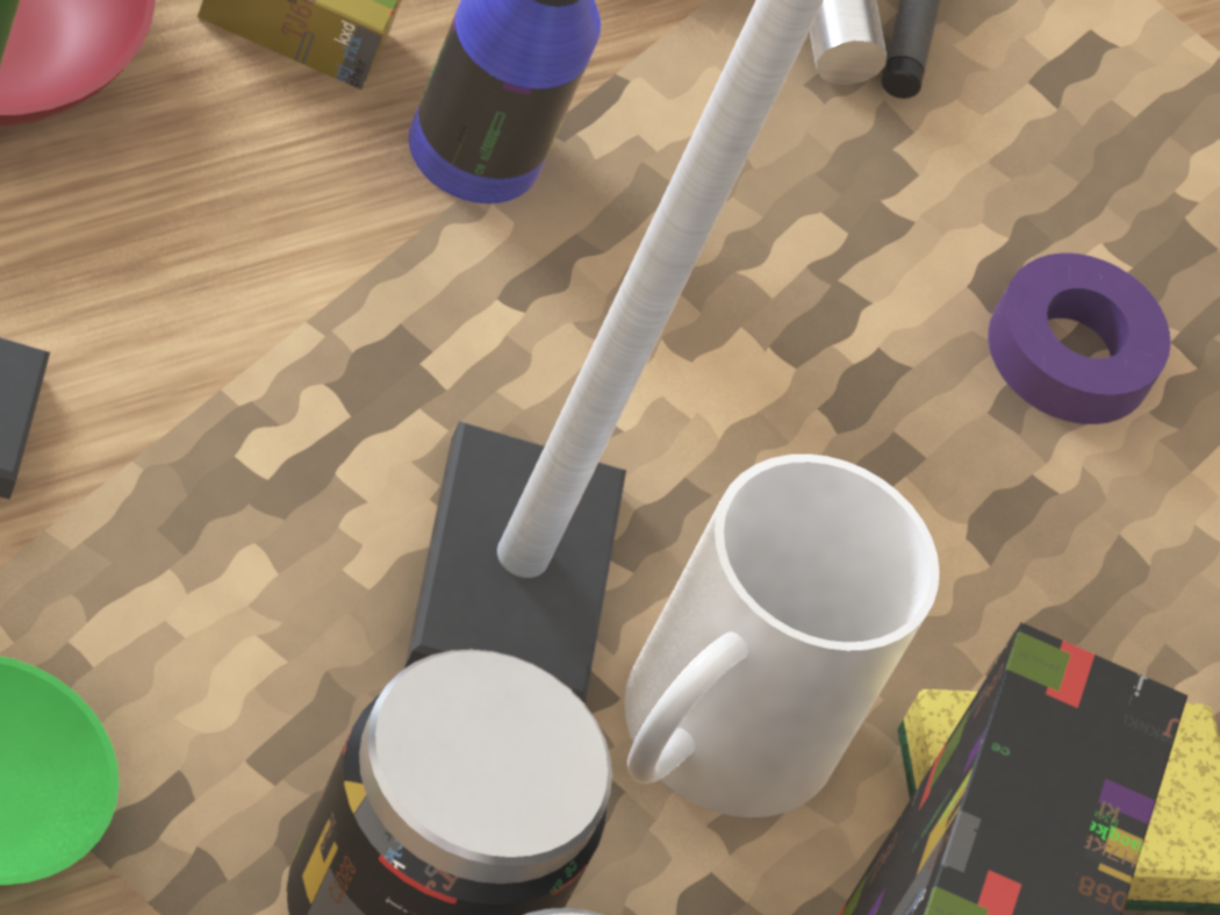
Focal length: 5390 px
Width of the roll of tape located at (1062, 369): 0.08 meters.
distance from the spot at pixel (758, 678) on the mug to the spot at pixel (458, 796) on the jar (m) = 0.17
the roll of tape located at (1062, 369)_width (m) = 0.08
